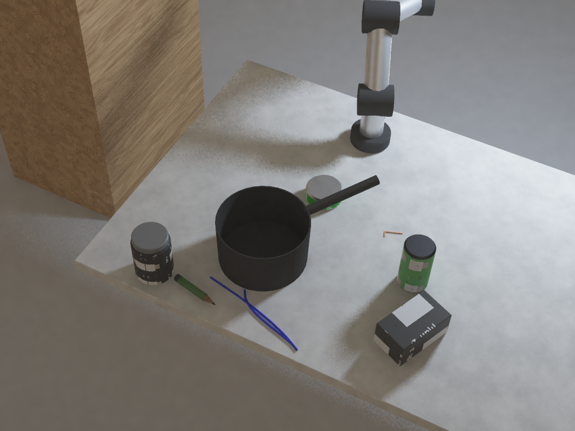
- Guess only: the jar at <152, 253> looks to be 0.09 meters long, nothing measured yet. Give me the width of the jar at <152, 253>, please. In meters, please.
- 0.08 meters
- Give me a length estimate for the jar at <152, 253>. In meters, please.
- 0.13 meters
